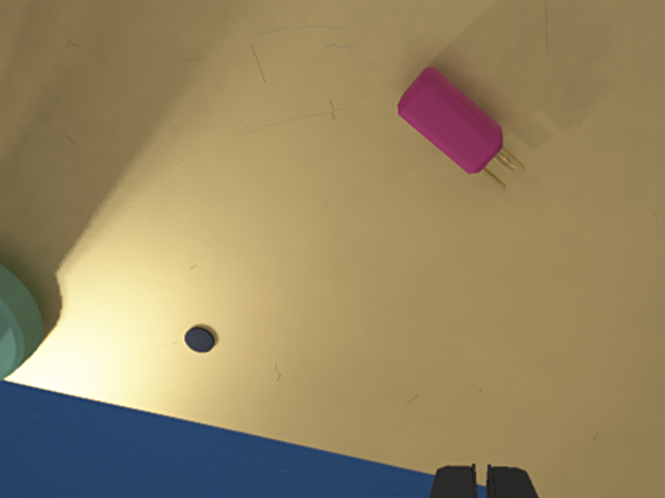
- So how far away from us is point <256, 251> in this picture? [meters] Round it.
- About 0.33 m.
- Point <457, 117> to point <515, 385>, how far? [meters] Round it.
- The distance is about 0.18 m.
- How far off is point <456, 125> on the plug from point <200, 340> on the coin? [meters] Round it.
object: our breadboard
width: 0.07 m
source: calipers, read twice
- Straight line: 0.21 m.
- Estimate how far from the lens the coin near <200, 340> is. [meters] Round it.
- I'd estimate 0.37 m.
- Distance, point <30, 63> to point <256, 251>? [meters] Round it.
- My estimate is 0.14 m.
